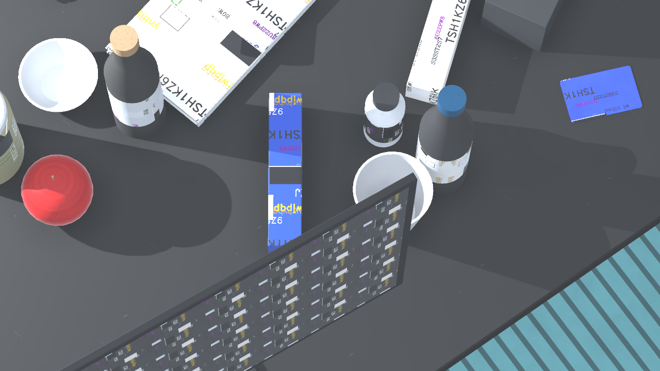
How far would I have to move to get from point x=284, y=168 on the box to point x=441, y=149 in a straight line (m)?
roughly 0.2 metres
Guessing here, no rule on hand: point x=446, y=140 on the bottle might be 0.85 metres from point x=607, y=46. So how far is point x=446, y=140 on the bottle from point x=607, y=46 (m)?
About 0.31 metres apart.
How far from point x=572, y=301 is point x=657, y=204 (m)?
Straight line: 0.89 metres.
